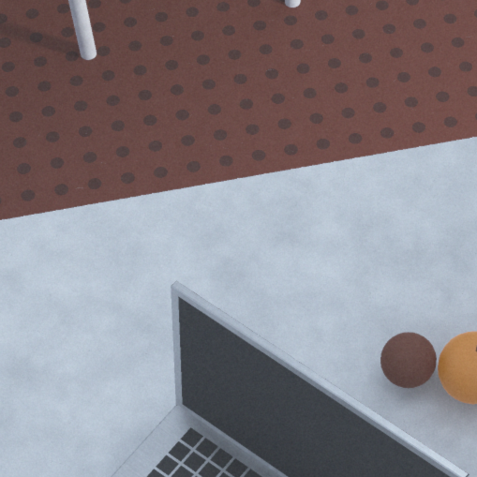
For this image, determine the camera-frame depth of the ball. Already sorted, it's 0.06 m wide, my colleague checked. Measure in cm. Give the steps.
Actual size = 6.0 cm, as given
Edges: (380, 359), (436, 359)
Size in pixels = 436 - 380 = 56 px
Focal length ≈ 1550 px
Distance from the camera = focal length * actual size / size in pixels = 1550 * 6.0 / 56 = 166.1 cm
